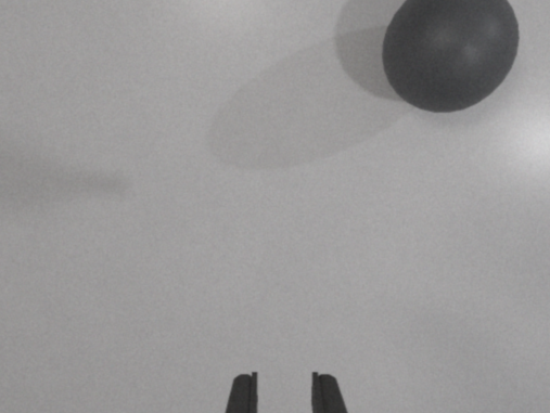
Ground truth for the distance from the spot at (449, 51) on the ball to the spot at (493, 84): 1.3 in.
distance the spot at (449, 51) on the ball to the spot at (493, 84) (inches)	1.3
